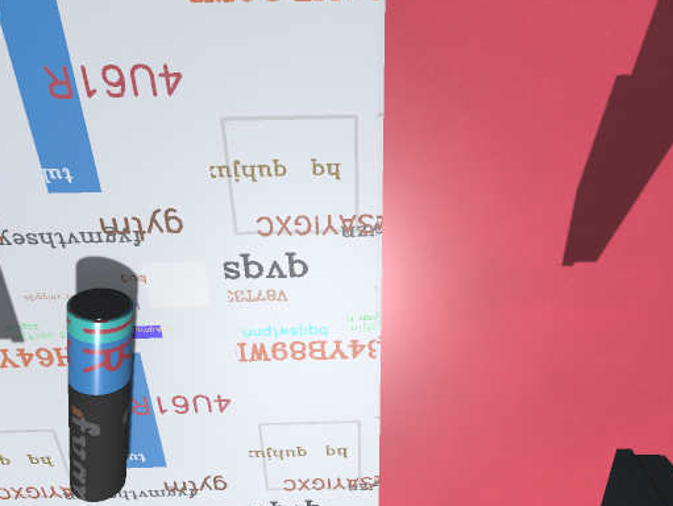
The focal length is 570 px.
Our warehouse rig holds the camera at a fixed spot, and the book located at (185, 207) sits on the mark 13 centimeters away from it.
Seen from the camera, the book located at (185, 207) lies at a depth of 13 centimeters.
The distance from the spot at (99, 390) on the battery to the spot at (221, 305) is 3.5 centimeters.
